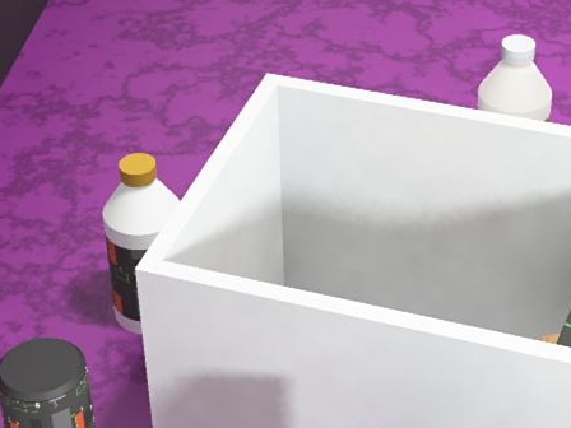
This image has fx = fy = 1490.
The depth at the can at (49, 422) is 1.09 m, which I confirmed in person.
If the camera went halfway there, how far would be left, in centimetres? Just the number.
54.5
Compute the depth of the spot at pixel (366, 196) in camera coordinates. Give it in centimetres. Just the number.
124.4
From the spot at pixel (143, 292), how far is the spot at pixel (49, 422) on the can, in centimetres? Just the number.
12.9
